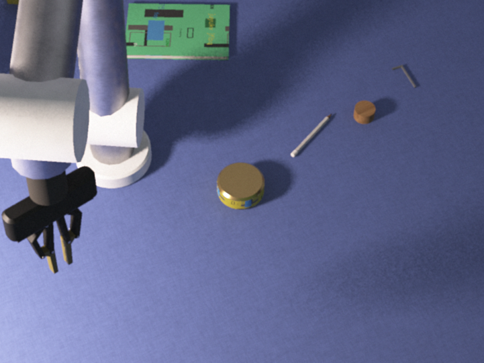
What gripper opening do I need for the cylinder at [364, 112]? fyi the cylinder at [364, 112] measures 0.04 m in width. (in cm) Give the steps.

Physical size ≈ 4.0 cm (given)
There's nothing to calculate: the width is 4.0 cm.
